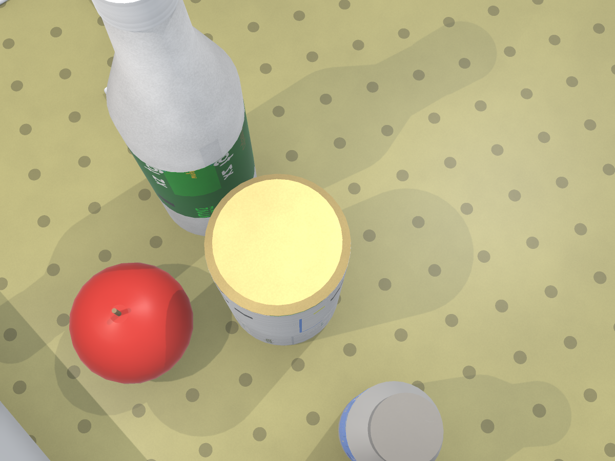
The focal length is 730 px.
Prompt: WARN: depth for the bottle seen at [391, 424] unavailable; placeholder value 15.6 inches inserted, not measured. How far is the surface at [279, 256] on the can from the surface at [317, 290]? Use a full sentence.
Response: Measured in 3D, the distance from the surface at [279, 256] on the can to the surface at [317, 290] is 0.9 inches.

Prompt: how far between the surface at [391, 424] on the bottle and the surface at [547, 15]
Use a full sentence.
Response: The Euclidean distance from the surface at [391, 424] on the bottle to the surface at [547, 15] measures 12.7 inches.

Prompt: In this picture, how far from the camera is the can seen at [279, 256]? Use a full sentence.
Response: The can seen at [279, 256] has a depth from the camera of 12.7 inches.

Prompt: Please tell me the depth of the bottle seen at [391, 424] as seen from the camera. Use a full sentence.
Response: Along the camera's viewing axis, the bottle seen at [391, 424] is 11.8 inches out.

